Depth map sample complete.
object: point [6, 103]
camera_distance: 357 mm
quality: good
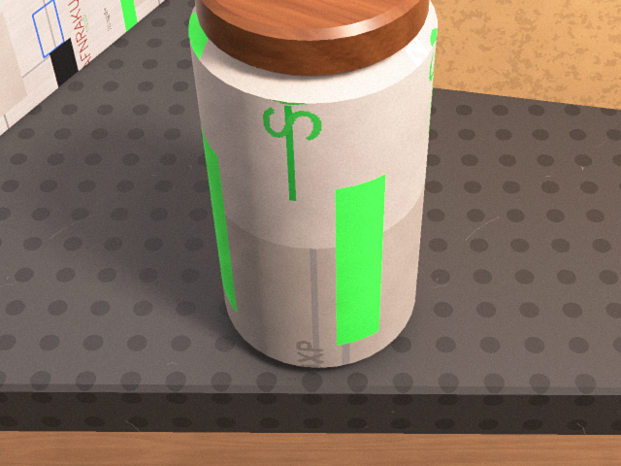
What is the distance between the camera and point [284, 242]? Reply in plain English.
Depth: 250 mm.
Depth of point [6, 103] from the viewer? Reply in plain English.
The camera is 357 mm from point [6, 103].
